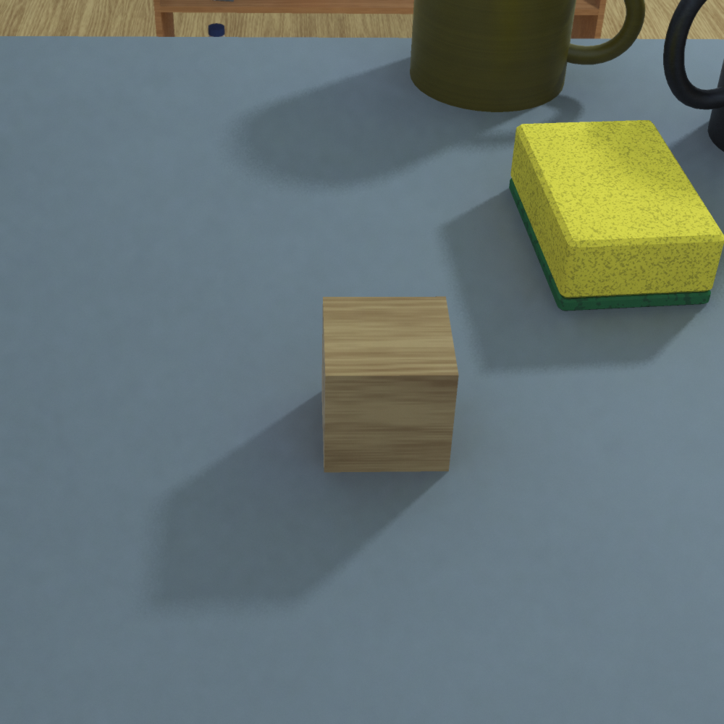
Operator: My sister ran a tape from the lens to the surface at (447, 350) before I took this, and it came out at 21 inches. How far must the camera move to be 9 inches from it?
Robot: 12 inches
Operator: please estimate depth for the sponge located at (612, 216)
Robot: 25.5 inches
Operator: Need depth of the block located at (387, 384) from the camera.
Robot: 20.5 inches
